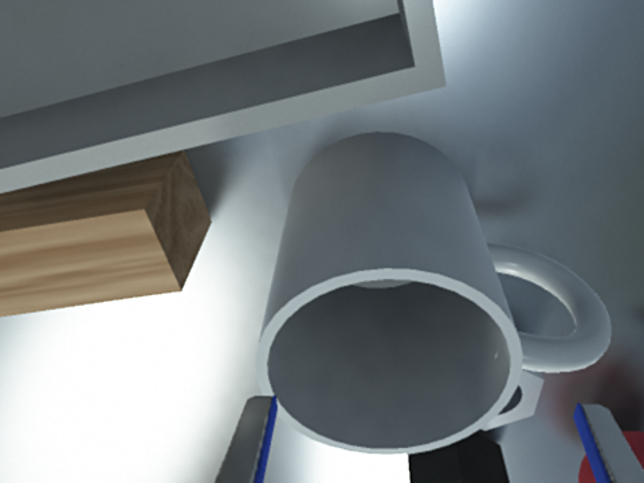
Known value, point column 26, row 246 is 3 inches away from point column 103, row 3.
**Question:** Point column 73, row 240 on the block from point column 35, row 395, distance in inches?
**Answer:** I get 5.7 inches.

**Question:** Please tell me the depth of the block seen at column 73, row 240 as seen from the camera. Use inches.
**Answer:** That's 6.5 inches.

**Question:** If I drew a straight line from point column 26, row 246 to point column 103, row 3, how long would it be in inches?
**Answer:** 3 inches, going by the figure you gave.

